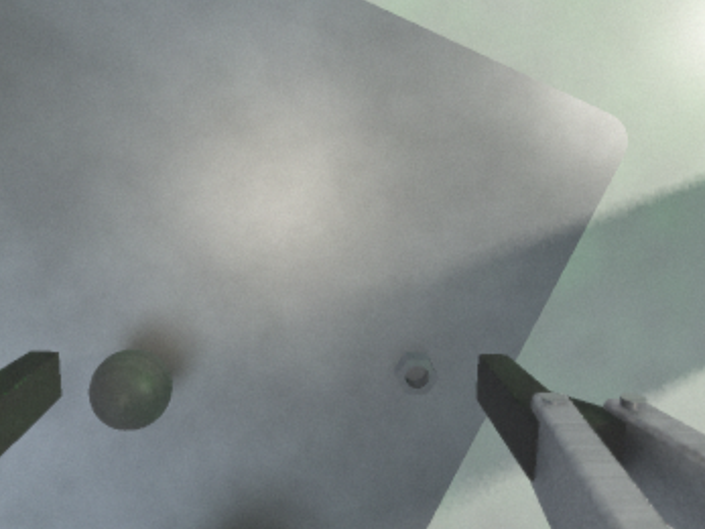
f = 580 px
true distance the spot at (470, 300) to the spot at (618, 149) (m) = 0.104
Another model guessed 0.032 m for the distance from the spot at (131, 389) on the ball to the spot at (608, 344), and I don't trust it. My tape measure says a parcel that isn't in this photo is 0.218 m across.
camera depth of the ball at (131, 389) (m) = 0.266
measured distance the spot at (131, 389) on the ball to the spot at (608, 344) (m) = 0.244
